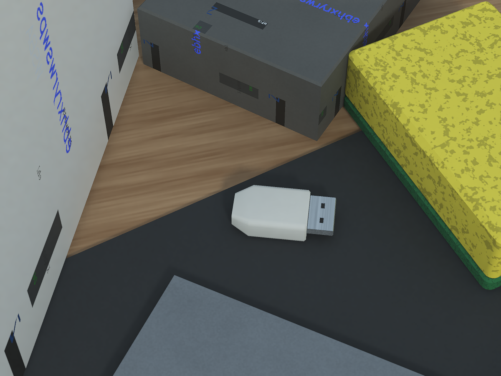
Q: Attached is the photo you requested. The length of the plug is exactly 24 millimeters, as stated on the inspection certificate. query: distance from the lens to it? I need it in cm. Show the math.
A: Physical span = 2.4 cm (your figure)
Edges: (233, 208), (334, 218)
Span in pixels = √((334 - 233)² + (218 - 208)²) = 101 px
Focal length ≈ 1050 px
Depth = focal length × physical span / span in pixels = 1050 × 2.4 / 101 = 25.0 cm
